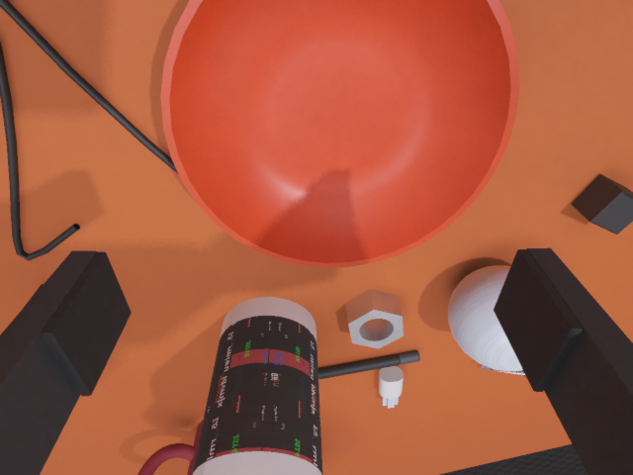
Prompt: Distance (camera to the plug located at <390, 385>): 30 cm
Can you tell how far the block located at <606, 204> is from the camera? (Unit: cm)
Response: 19.9

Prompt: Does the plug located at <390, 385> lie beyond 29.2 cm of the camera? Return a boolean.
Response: True

